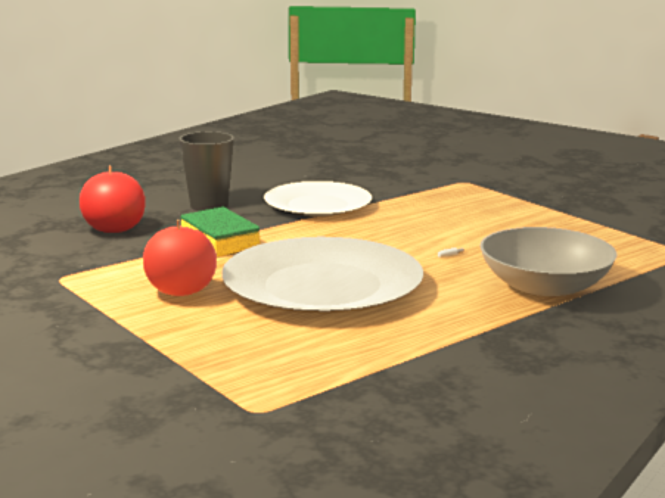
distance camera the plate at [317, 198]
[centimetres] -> 145.6
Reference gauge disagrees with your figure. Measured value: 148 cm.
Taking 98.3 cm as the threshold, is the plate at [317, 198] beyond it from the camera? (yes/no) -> Yes
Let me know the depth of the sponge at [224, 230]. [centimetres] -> 126.9
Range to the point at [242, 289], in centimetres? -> 112.4
